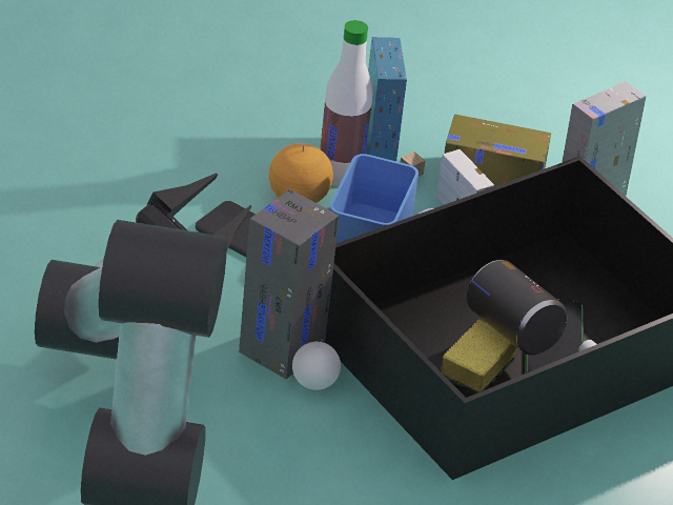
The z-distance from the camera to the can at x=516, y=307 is 2.9 metres.
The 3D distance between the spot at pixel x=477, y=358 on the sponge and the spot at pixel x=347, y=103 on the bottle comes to 0.41 metres.
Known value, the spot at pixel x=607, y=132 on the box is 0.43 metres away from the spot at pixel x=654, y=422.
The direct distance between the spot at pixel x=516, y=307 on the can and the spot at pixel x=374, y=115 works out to 0.42 metres.
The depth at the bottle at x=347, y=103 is 3.29 metres.
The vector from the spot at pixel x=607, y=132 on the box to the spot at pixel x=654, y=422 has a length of 0.43 metres.
